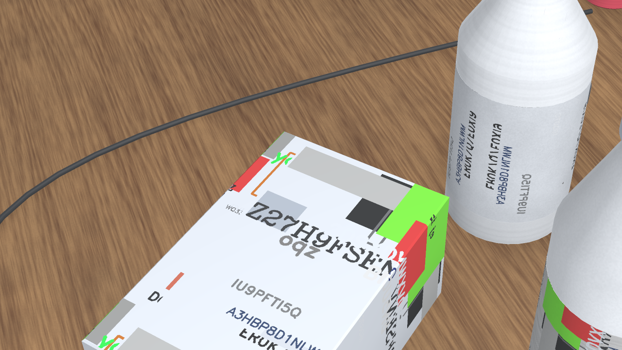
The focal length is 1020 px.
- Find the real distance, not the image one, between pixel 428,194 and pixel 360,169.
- 3.2 cm
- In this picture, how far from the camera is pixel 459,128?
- 46.2 cm
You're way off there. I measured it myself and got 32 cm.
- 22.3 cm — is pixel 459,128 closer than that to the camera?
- No
